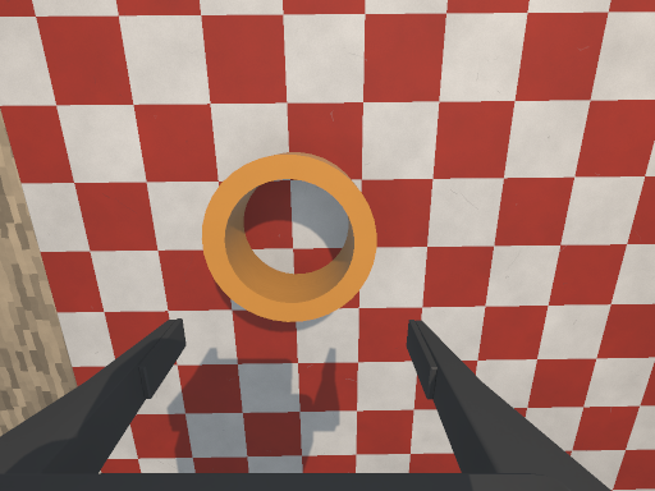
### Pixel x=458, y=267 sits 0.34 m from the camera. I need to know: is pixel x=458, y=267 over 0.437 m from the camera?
no

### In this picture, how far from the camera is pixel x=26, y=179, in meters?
roughly 0.309 m

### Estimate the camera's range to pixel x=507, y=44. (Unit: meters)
roughly 0.281 m

